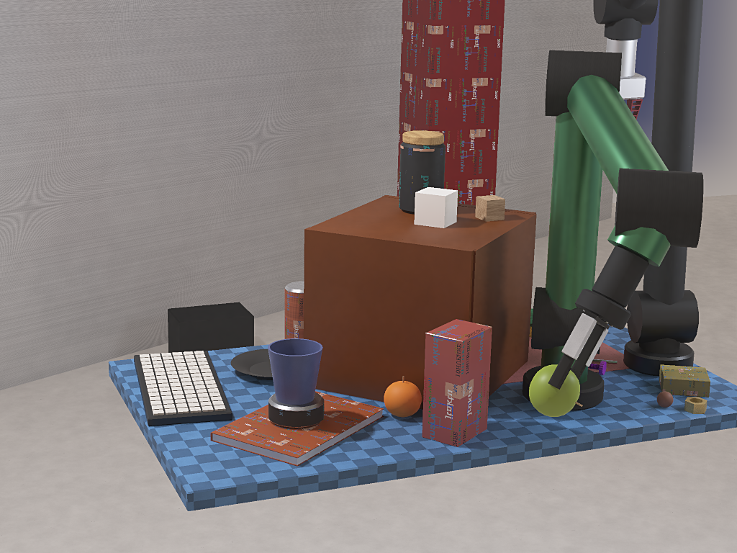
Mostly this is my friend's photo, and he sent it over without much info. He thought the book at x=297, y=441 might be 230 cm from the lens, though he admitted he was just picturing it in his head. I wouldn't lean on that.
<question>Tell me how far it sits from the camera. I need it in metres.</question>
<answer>1.83 m</answer>
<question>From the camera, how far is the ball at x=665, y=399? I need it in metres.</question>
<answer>2.02 m</answer>
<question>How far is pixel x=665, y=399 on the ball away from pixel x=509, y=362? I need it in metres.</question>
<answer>0.27 m</answer>
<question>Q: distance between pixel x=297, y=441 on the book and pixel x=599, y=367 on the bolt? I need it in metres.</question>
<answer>0.61 m</answer>
